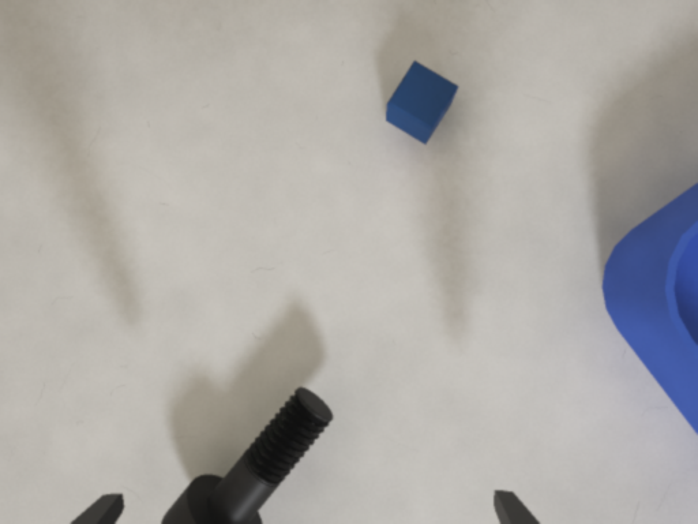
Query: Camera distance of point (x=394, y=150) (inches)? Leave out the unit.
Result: 6.3
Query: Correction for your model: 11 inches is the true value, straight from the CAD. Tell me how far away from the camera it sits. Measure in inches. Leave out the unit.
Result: 11
